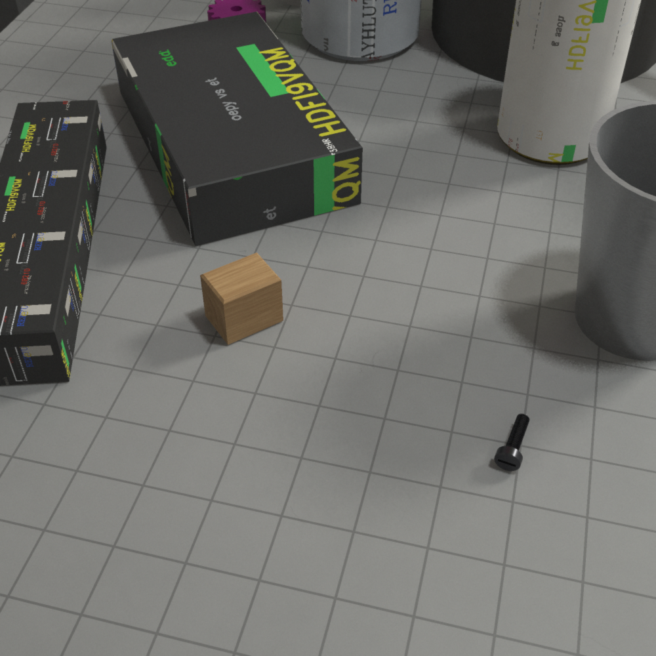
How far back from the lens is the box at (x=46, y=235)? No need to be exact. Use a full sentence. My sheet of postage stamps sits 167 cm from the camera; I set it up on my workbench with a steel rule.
The depth at the box at (x=46, y=235) is 45 cm.
